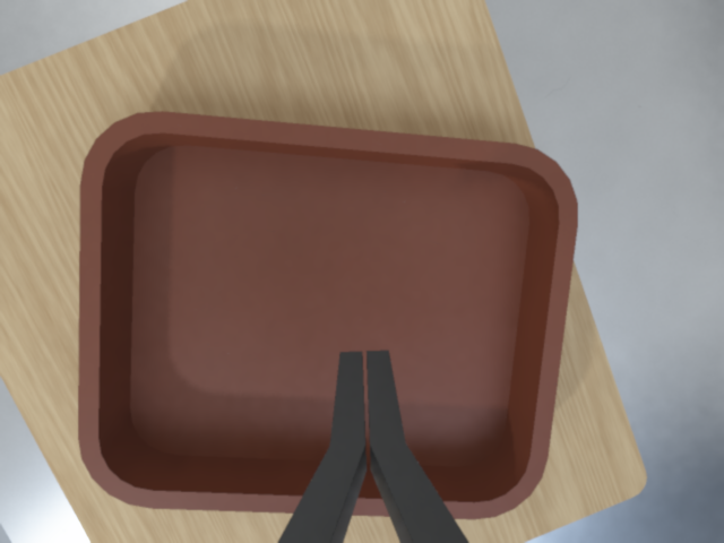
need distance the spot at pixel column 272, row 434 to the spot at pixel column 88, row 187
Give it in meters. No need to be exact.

0.12 m

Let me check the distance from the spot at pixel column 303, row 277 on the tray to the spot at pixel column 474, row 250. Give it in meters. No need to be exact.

0.07 m

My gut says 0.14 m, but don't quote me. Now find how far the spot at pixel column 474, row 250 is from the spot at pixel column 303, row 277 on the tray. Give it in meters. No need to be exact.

0.07 m

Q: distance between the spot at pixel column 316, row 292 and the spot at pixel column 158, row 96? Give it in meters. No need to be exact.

0.1 m

